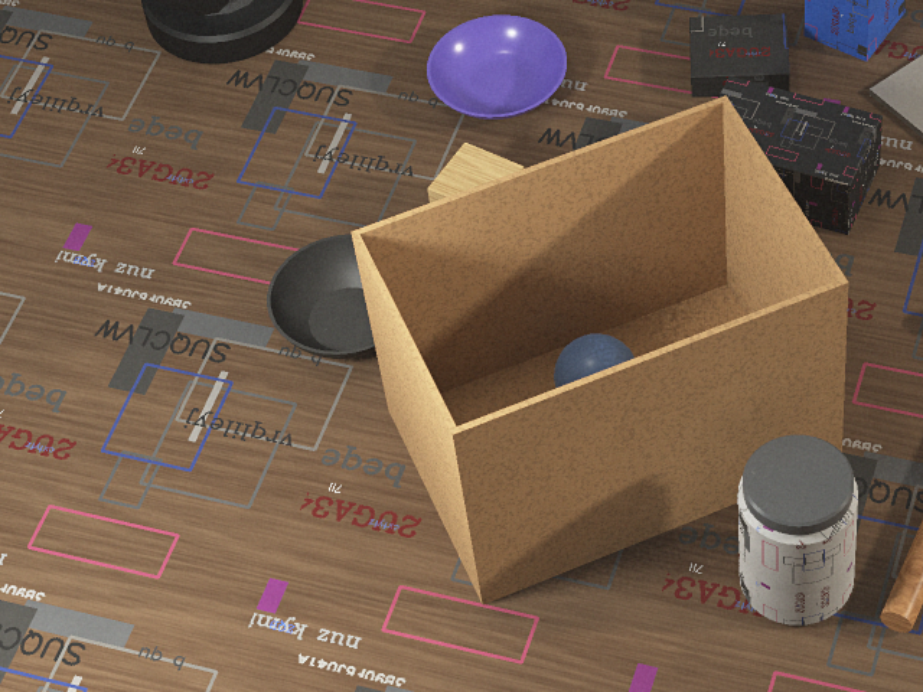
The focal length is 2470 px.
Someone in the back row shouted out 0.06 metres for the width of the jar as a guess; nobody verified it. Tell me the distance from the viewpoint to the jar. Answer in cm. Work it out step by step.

Actual span ≈ 8.3 cm
Edge pixels: (739, 529), (855, 529)
Span in pixels = 855 − 739 = 116 px
Distance from the camera = focal length × actual span ÷ span in pixels = 2470 × 8.3 ÷ 116 = 176.7 cm
